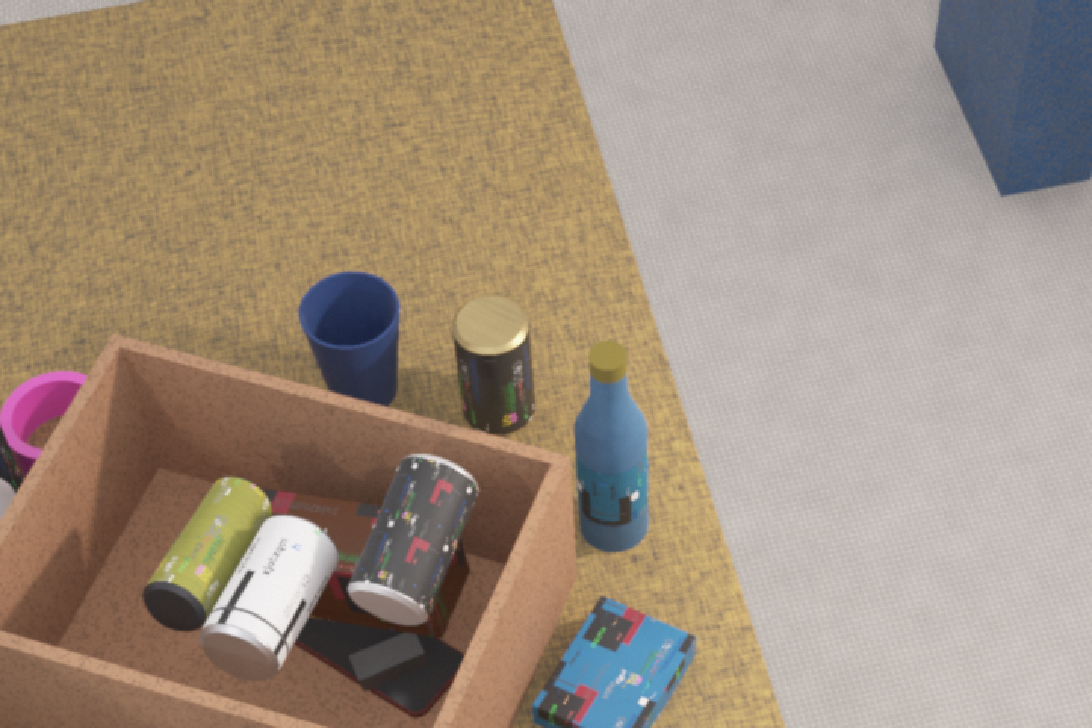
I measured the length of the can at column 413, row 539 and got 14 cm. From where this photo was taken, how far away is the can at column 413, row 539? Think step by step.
True size ≈ 14.0 cm, as given
Endpoints: (381, 618), (445, 460)
Apparent size = sqrt((445 - 381)^2 + (618 - 460)^2) = 170 px
Focal length ≈ 2220 px
Distance from the camera = focal length * true size / apparent size = 2220 * 14.0 / 170 = 182.8 cm
